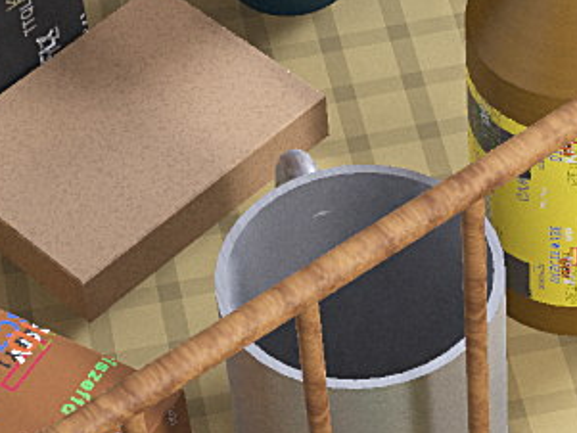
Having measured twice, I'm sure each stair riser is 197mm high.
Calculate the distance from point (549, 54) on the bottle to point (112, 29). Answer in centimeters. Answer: The straight-line distance between point (549, 54) on the bottle and point (112, 29) is 21cm.
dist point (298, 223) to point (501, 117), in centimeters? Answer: A straight line from point (298, 223) to point (501, 117) would be 6.7cm long.
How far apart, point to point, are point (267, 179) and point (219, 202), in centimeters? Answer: Measured point to point, point (267, 179) and point (219, 202) are 2.3cm apart.
